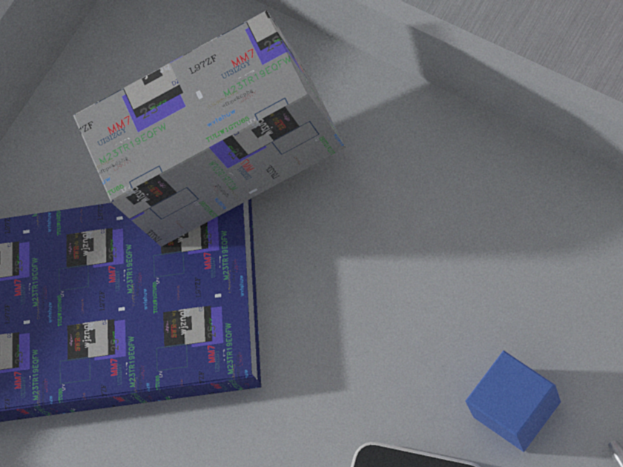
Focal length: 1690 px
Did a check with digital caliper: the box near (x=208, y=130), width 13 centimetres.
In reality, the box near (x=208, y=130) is 13 centimetres wide.
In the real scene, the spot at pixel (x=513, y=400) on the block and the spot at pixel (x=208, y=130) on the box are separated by 22.5 centimetres, point to point.
